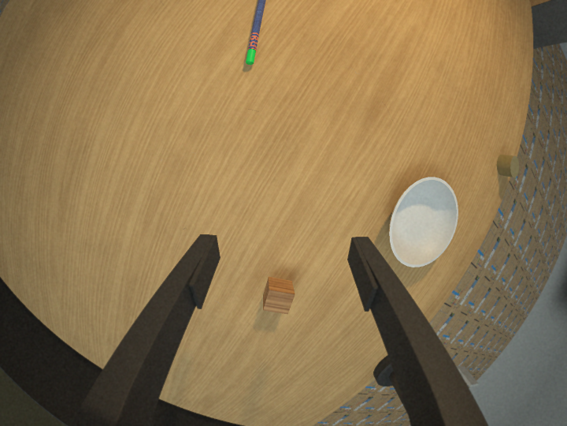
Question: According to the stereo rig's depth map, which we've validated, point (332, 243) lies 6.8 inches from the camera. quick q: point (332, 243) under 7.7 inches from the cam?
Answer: yes

